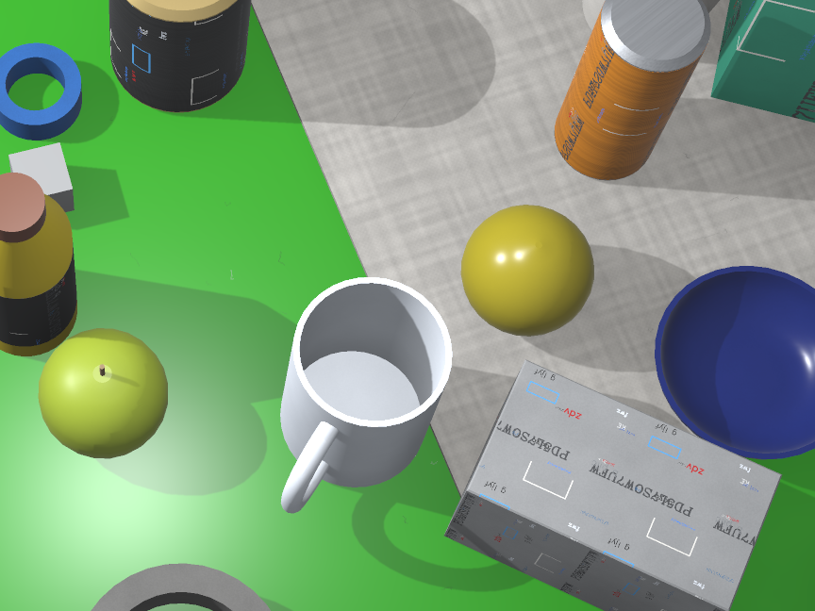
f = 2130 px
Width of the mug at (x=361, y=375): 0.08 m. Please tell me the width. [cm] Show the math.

True span ≈ 8.0 cm, as given
Answer: 8.0 cm
